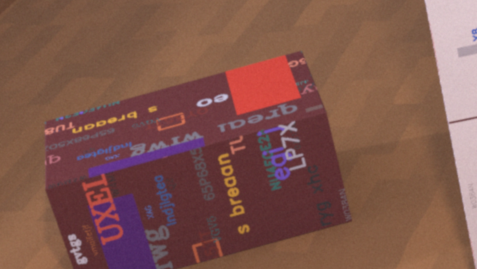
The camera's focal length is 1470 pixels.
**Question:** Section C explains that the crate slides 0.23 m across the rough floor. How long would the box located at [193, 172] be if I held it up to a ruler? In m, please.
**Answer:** approximately 0.156 m

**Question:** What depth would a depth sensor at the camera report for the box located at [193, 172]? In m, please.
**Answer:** approximately 0.796 m

